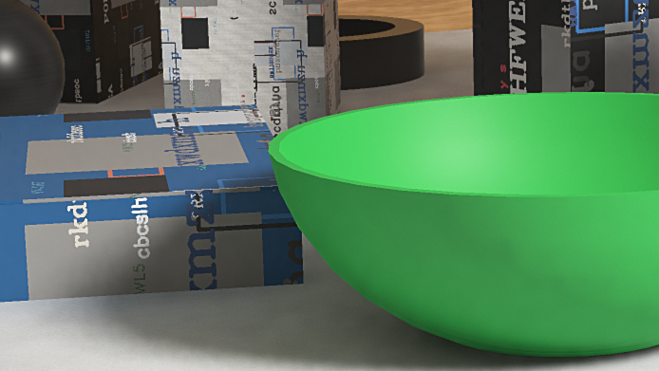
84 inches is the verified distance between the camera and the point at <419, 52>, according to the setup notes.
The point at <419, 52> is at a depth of 84 inches.
